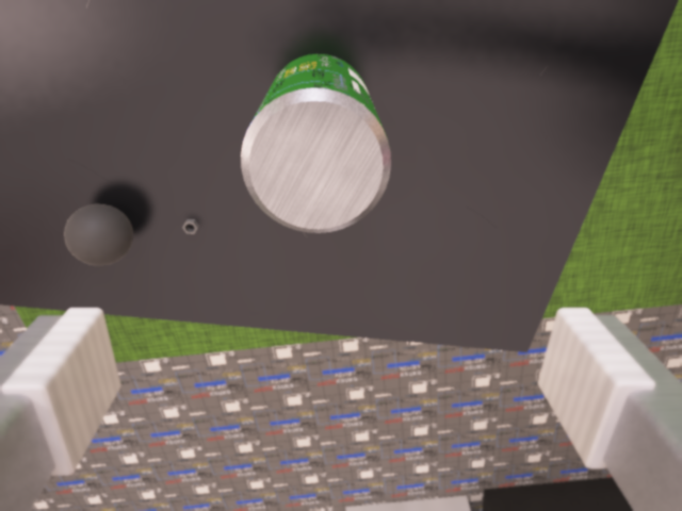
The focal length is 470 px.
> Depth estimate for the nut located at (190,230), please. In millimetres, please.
The camera is 351 mm from the nut located at (190,230).
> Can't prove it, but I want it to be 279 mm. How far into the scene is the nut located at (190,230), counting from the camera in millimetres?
About 351 mm.
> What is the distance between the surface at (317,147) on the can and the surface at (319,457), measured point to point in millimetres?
1674 mm
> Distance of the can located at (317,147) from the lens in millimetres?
The camera is 201 mm from the can located at (317,147).
